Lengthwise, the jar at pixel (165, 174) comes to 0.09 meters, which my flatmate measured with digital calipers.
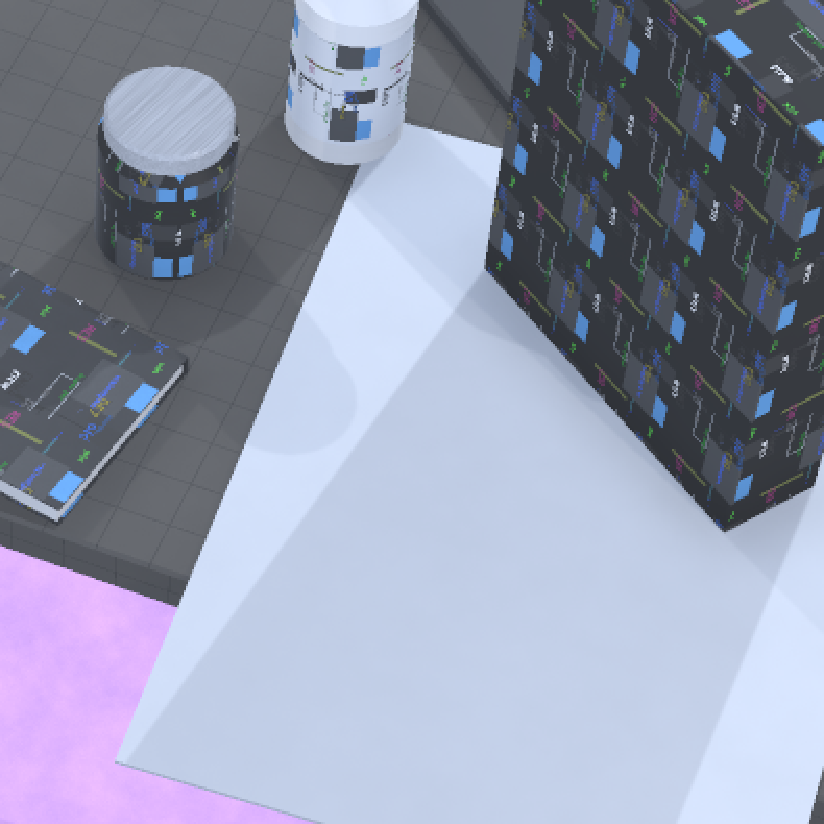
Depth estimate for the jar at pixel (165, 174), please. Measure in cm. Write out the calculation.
Real span ≈ 9.0 cm (as stated)
Edge pixels: (163, 279), (170, 68)
Span in pixels = √((170 - 163)² + (279 - 68)²) = 211 px
Focal length ≈ 3750 px
Depth = focal length · real span / span in pixels = 3750 · 9.0 / 211 = 160.0 cm
